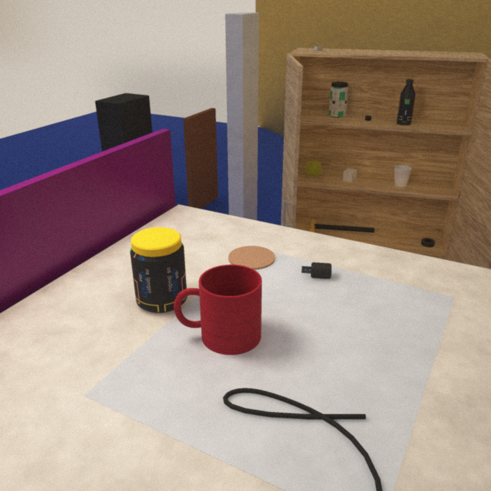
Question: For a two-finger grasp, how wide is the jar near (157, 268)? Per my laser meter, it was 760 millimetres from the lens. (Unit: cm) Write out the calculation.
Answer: Distance ≈ 76.0 cm (given)
Opposite edges: (132, 271), (185, 268)
Size in the image = √((185 - 132)² + (271 - 268)²) = 53 px
Focal length ≈ 500 px
True size = distance · size in the image / focal length = 76.0 · 53 / 500 = 8.1 cm
